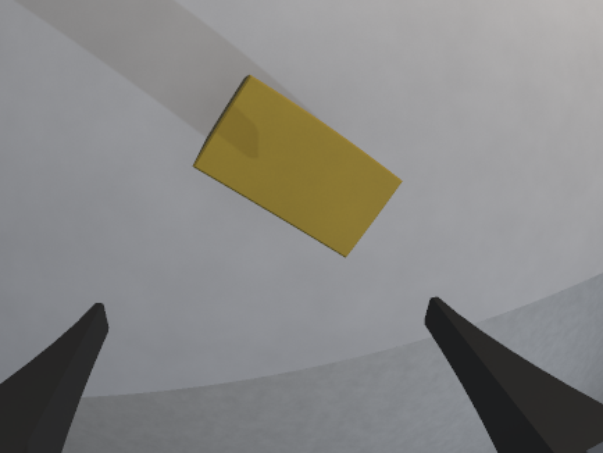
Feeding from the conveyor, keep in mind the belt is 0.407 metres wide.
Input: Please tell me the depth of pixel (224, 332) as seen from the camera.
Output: about 0.245 metres
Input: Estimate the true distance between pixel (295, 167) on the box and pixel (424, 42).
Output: about 0.128 metres
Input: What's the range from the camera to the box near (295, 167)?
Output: about 0.136 metres
